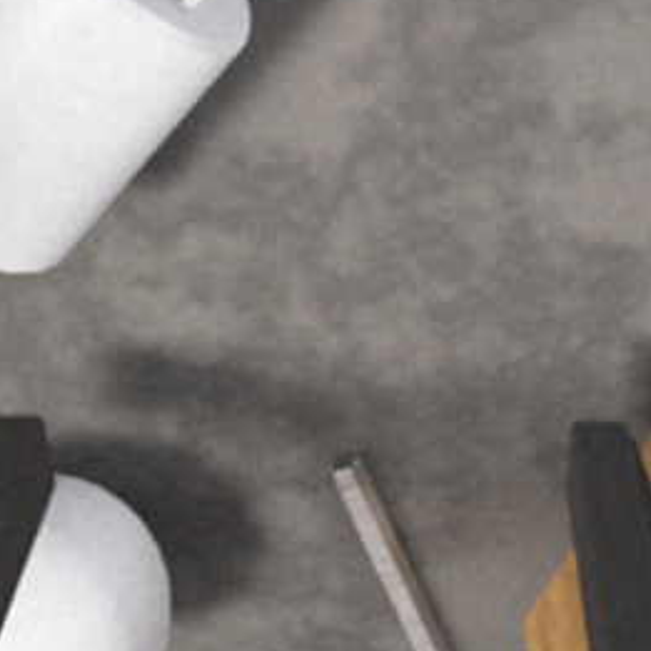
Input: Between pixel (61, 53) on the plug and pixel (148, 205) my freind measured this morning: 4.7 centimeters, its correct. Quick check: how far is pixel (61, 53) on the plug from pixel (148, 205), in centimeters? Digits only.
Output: 4.7
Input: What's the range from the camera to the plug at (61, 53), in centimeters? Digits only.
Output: 13
